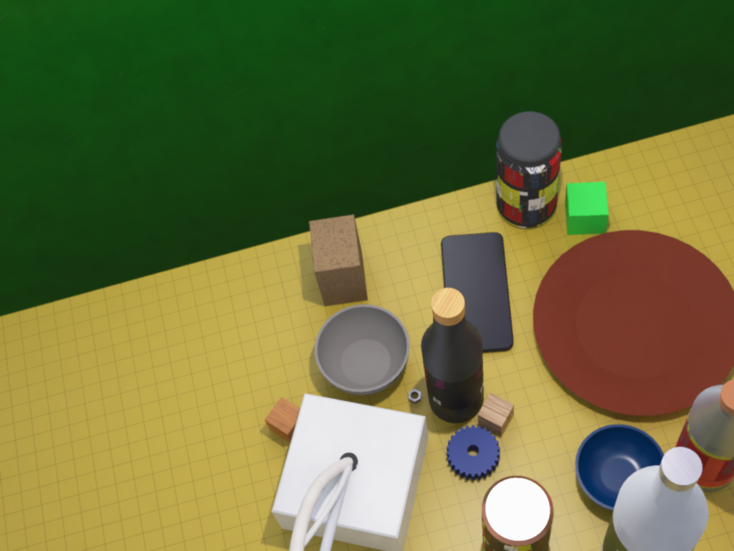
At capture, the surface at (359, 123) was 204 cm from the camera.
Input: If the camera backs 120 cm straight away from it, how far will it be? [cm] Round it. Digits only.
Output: 324
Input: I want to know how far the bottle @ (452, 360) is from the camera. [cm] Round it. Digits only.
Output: 134
